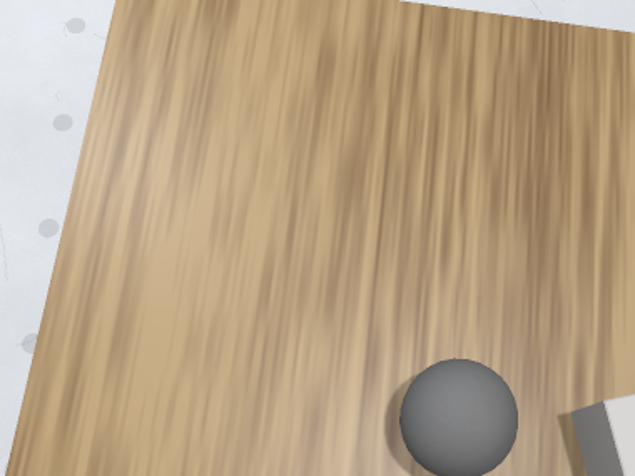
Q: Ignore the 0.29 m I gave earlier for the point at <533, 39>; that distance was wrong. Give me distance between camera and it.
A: 0.332 m
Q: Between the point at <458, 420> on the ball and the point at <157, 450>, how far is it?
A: 0.106 m
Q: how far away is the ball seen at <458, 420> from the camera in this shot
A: 0.246 m
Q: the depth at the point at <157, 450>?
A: 0.283 m
